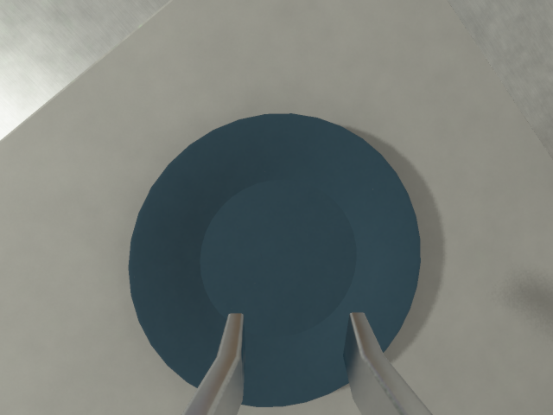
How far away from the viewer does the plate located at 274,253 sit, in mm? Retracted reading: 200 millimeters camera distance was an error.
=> Seen from the camera, the plate located at 274,253 lies at a depth of 267 millimeters.
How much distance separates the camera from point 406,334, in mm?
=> The z-distance from the camera to point 406,334 is 300 millimeters.
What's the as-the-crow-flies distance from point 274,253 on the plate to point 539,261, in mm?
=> Measured point to point, point 274,253 on the plate and point 539,261 are 251 millimeters apart.
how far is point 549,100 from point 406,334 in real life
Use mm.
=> Measured in 3D, the distance from point 406,334 to point 549,100 is 1306 millimeters.
